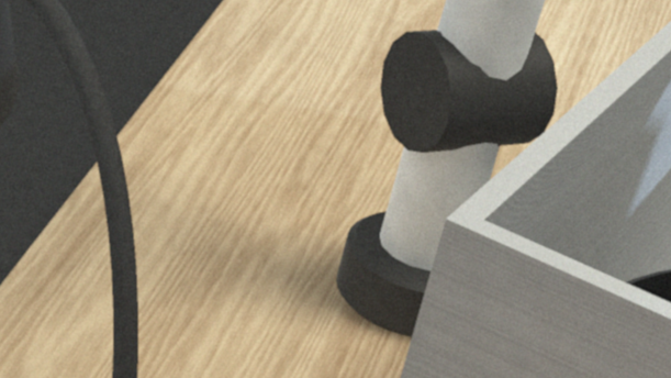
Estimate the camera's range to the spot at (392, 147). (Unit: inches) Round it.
59 inches
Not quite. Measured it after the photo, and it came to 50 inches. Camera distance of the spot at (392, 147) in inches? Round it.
50 inches
